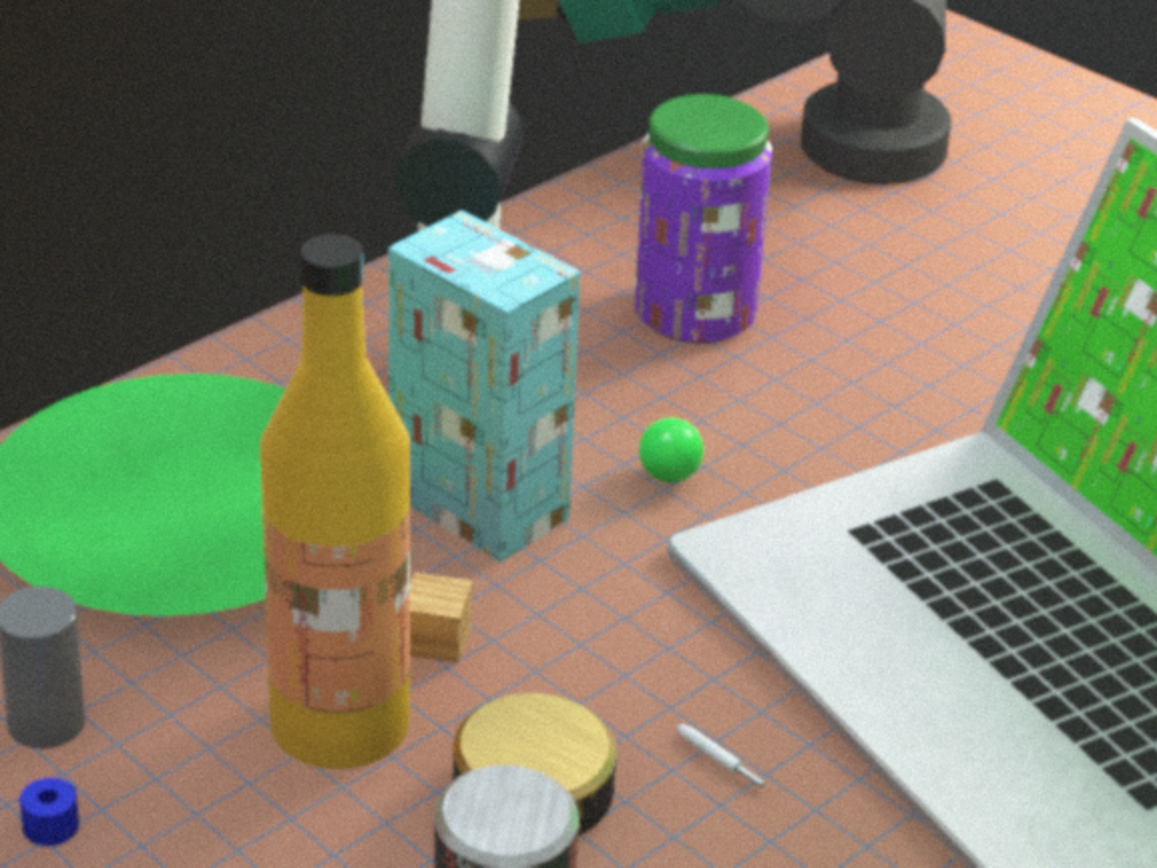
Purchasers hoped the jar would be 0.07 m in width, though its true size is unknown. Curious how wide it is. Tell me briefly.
0.08 m, roughly.
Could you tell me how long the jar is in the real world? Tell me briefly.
0.16 m.
